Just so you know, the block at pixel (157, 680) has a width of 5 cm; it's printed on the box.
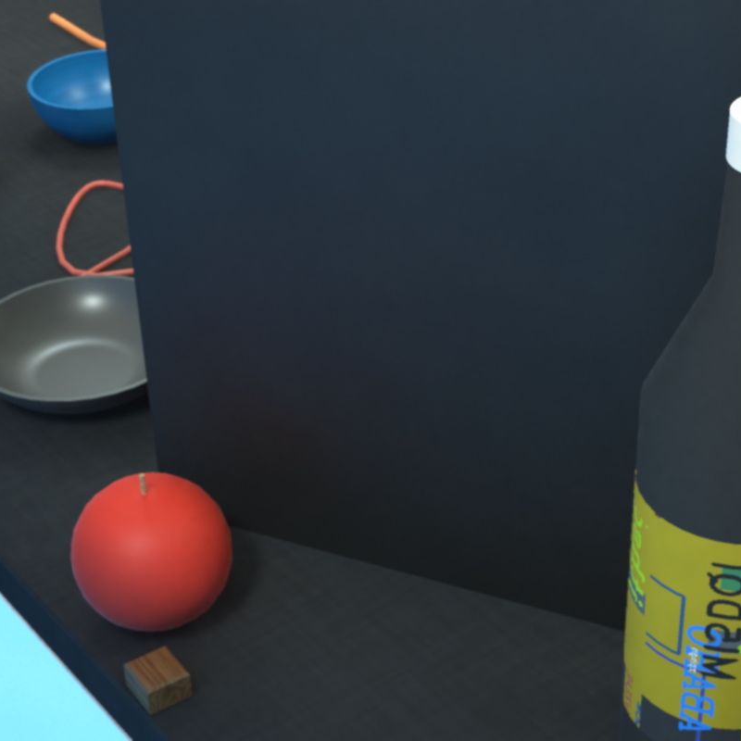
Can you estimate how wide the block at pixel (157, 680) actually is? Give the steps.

Real size ≈ 5.0 cm (your figure)
So the width is 5.0 cm.
